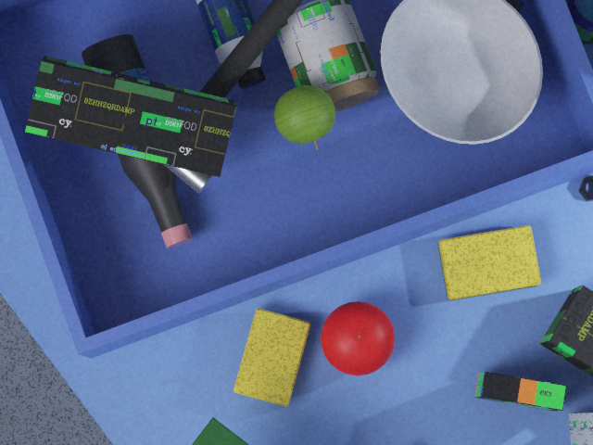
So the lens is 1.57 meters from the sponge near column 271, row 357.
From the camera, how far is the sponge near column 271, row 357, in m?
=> 1.57
